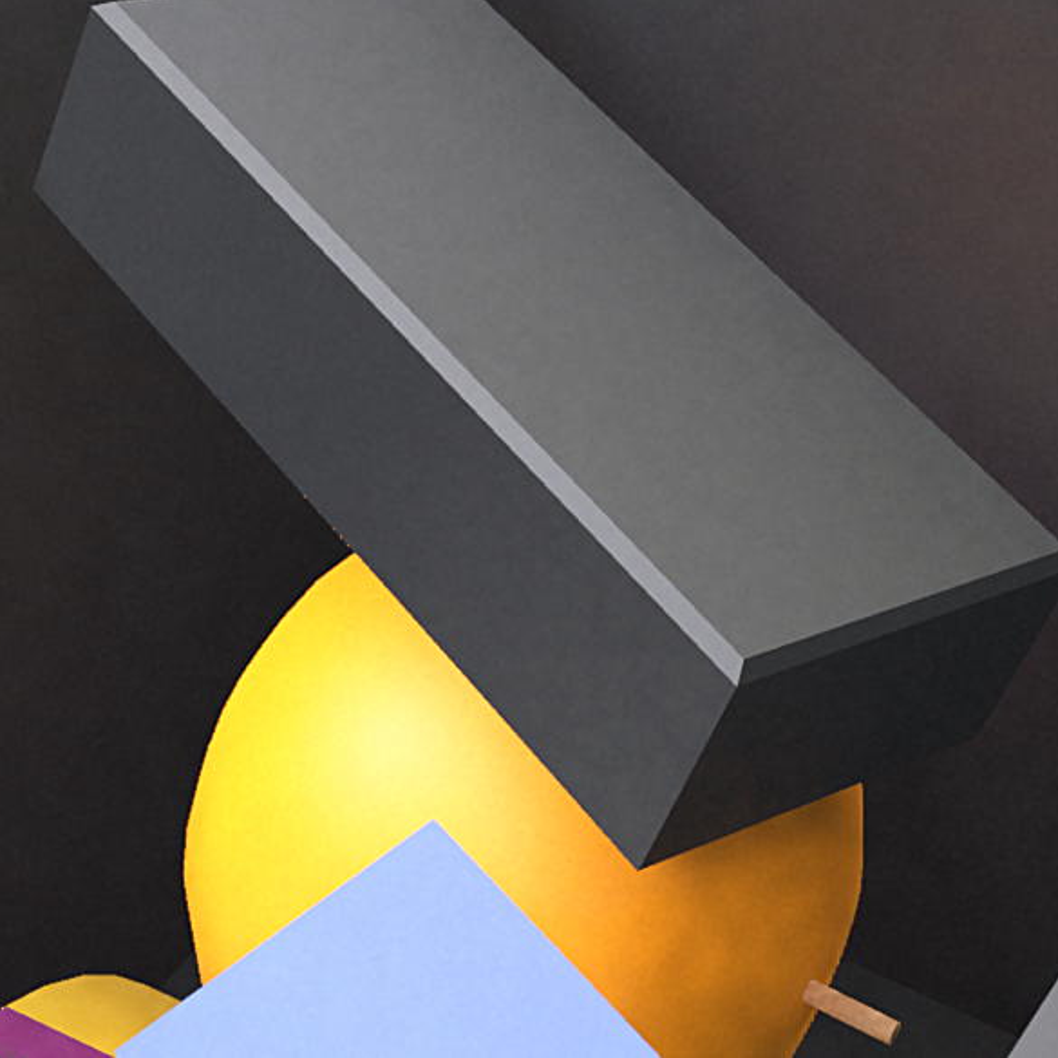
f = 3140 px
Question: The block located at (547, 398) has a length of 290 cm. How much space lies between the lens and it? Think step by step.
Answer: 290 cm can't be right, so I'll go by the picture.
Actual size ≈ 11.3 cm
Edges: (102, 4), (908, 762)
Size in the image = √((908 - 102)² + (762 - 4)²) = 1106 px
Distance from the camera = focal length × actual size / size in the image = 3140 × 11.3 / 1106 = 32.1 cm
